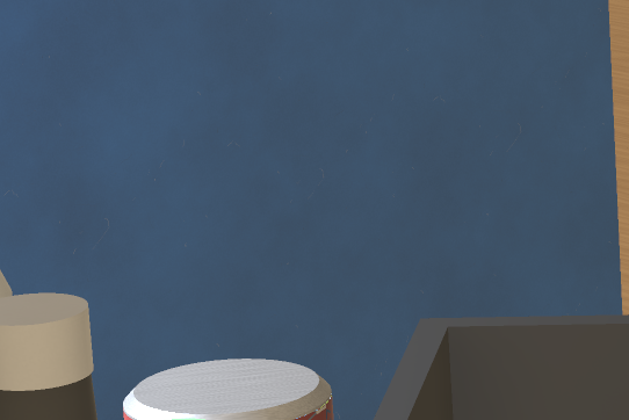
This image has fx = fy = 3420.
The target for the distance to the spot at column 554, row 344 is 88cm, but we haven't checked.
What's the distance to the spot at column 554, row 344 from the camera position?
122.3cm
